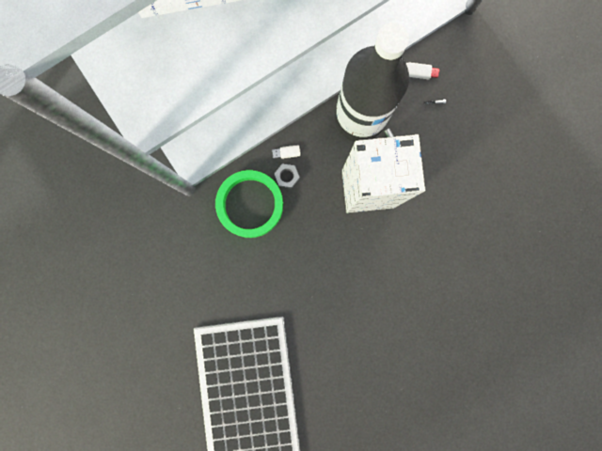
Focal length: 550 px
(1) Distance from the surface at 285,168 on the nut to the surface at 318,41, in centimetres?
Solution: around 26.4 centimetres
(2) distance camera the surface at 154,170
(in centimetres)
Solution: around 60.7 centimetres
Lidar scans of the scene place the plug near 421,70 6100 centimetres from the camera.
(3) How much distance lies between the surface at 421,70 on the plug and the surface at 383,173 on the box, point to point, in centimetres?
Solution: around 28.6 centimetres
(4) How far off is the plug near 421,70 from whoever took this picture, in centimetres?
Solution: About 82.5 centimetres, going by the photo. Is 6100 centimetres a typo?
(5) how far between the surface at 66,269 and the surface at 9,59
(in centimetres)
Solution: around 55.4 centimetres
